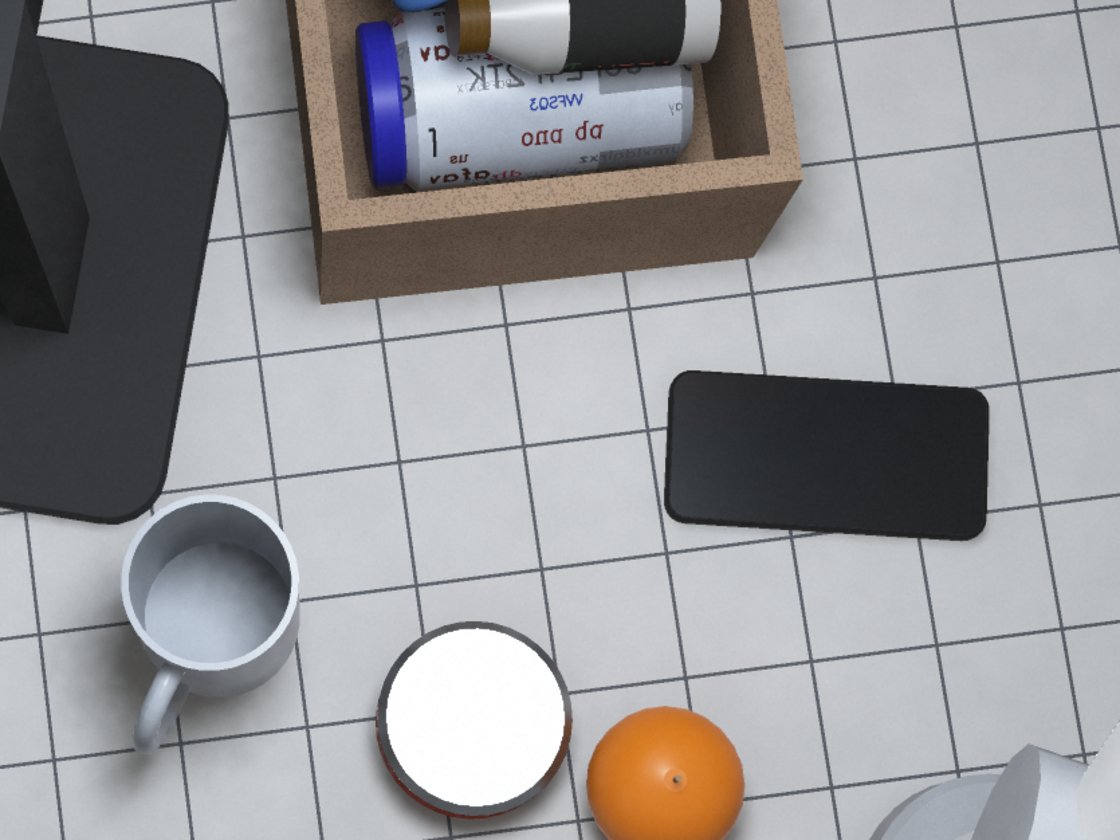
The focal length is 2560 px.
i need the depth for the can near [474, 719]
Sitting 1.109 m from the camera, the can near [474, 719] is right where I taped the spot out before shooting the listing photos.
1.109 m
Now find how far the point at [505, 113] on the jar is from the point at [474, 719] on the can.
~0.263 m
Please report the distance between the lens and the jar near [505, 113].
~1.106 m
